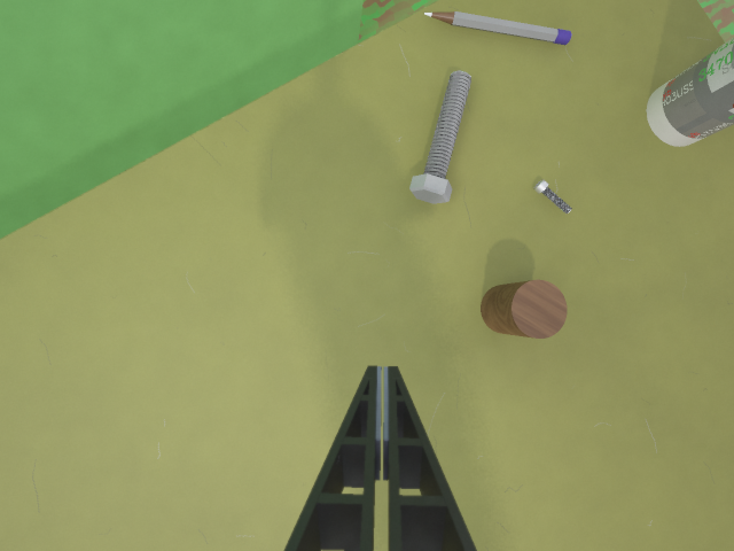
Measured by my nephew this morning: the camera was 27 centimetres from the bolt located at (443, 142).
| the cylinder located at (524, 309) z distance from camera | 23.6 centimetres |
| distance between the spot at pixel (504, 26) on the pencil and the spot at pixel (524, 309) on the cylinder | 21.6 centimetres |
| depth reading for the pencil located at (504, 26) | 29.5 centimetres |
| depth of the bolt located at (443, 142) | 27 centimetres |
